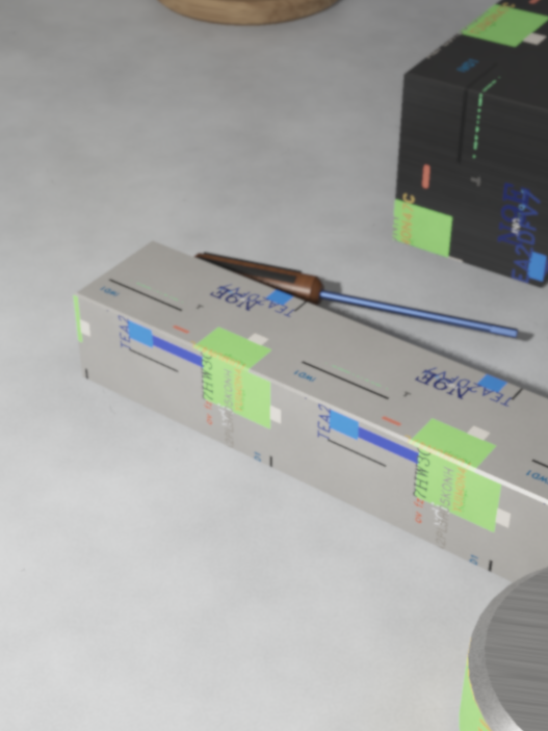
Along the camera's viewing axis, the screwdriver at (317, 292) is 532 millimetres out.
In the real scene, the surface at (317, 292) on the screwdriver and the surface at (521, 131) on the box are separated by 99 millimetres, point to point.
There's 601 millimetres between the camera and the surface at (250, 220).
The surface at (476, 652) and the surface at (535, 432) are 90 millimetres apart.
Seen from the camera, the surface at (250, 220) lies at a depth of 601 millimetres.
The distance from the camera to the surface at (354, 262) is 574 millimetres.
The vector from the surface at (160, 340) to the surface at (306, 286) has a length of 88 millimetres.
